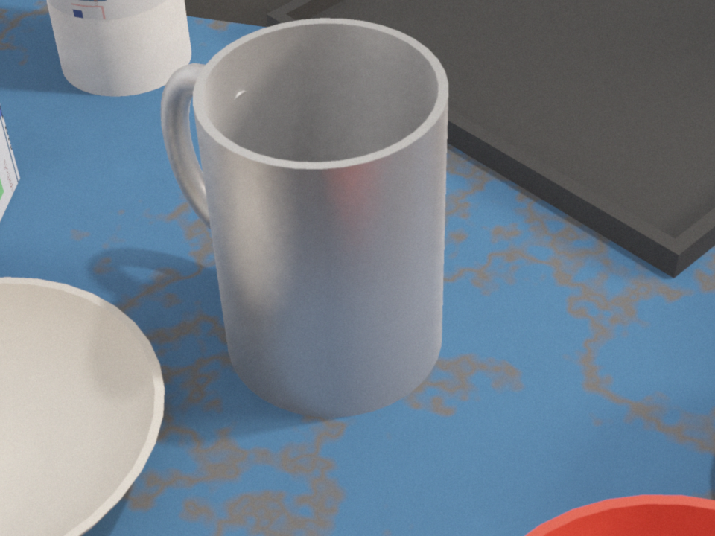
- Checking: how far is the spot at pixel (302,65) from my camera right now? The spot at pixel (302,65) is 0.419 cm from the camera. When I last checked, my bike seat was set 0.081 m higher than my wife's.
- 0.419 cm can't be right. It looks like about 0.419 m.
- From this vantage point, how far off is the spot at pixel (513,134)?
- Approximately 0.534 m.
